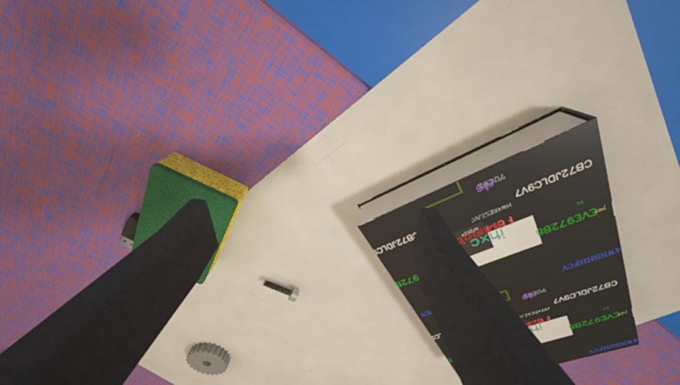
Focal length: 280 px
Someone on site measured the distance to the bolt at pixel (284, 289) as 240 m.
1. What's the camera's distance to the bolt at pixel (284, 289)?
About 241 millimeters, going by the photo. Is 240 m a typo?
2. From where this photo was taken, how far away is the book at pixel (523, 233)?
About 177 millimeters.
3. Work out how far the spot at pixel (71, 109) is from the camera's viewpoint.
I'd estimate 184 millimeters.
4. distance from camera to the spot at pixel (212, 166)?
That's 198 millimeters.
